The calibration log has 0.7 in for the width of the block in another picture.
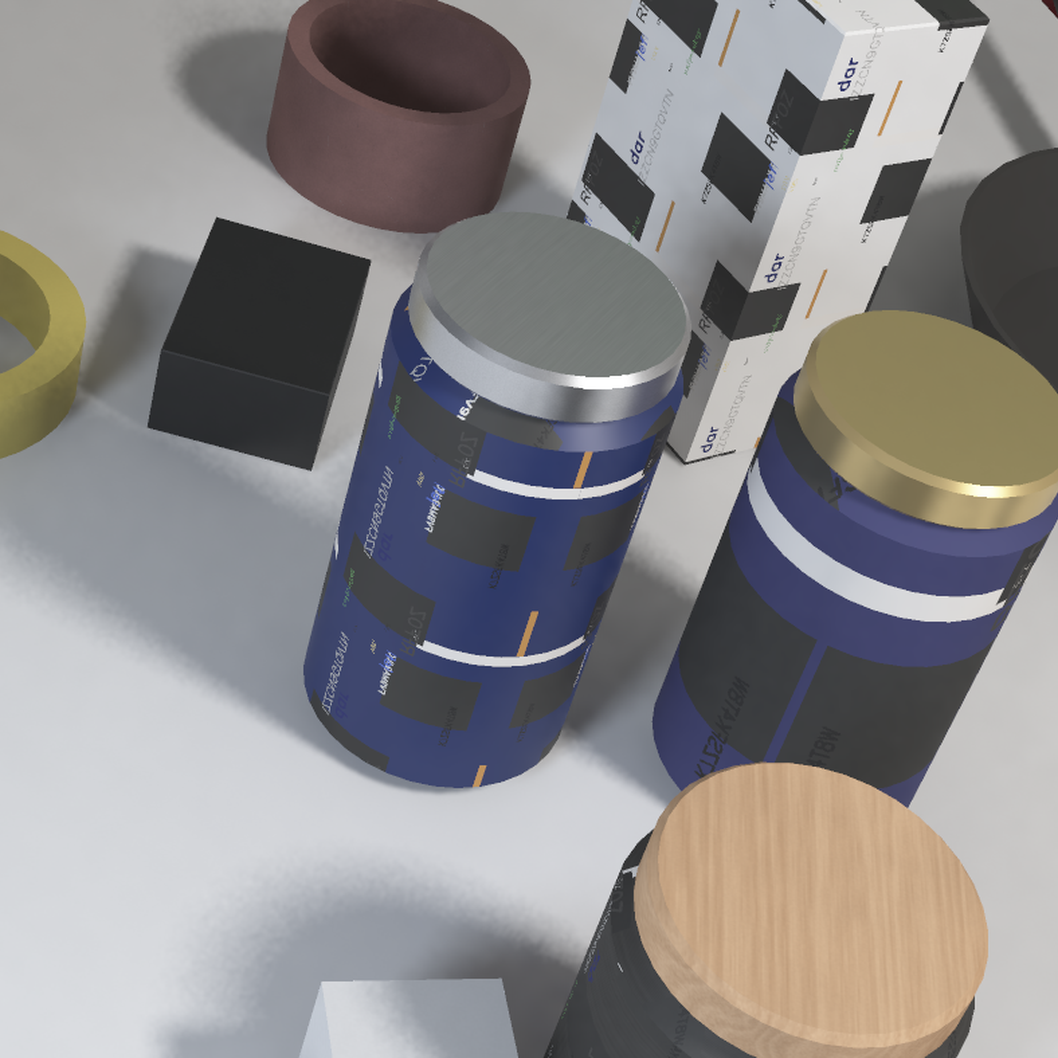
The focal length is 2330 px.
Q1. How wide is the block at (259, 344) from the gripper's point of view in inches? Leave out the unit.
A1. 2.2

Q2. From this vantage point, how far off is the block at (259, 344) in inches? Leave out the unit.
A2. 29.1

